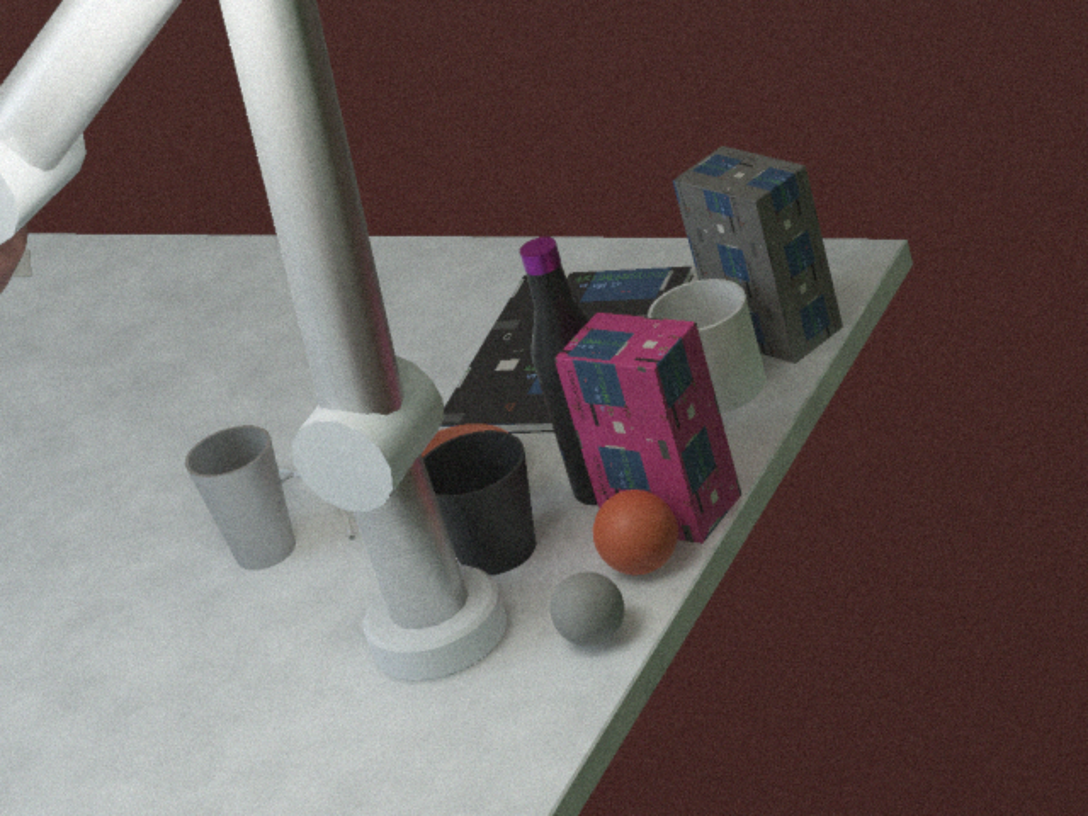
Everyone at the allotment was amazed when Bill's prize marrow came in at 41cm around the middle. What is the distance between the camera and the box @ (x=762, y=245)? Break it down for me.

Real size ≈ 18.8 cm
Edge pixels: (732, 149), (788, 361)
Apparent size = √((788 − 732)² + (361 − 149)²) = 219 px
Focal length ≈ 2720 px
Distance = focal length × real size ÷ apparent size = 2720 × 18.8 ÷ 219 = 233.5 cm
